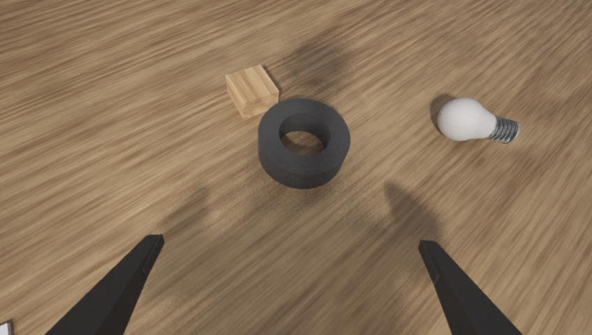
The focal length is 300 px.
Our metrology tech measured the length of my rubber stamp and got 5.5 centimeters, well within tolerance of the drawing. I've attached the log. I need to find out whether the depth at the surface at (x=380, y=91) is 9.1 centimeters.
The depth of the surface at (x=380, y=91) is 23.8 centimeters.
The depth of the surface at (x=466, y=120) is 19.8 centimeters.
